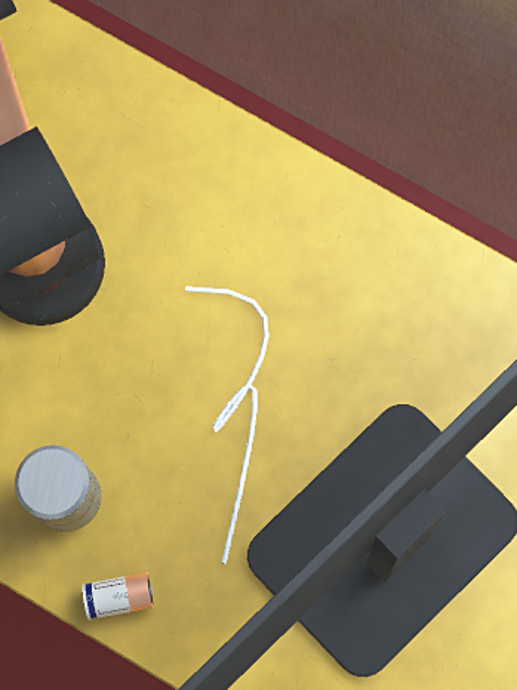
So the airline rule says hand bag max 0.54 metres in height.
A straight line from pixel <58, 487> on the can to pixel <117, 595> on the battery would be 0.13 metres long.
